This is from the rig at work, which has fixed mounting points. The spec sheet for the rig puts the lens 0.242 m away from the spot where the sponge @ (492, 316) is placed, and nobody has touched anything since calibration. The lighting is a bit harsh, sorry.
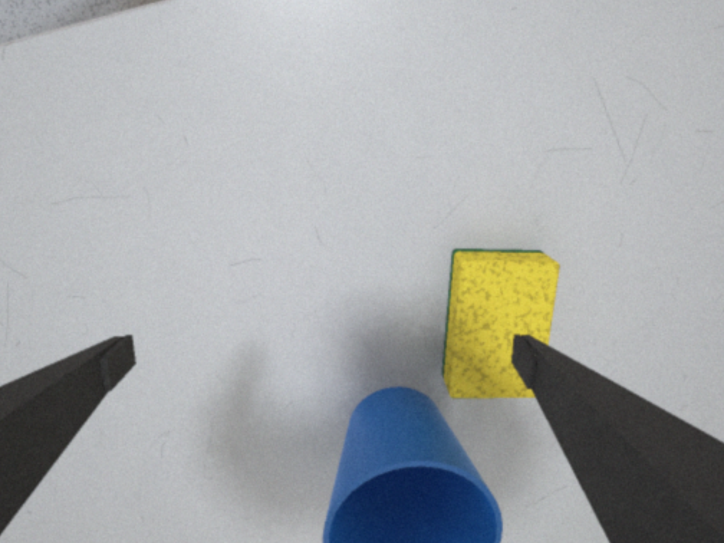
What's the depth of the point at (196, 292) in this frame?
0.257 m
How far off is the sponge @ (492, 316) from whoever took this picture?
0.242 m
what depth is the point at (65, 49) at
0.217 m
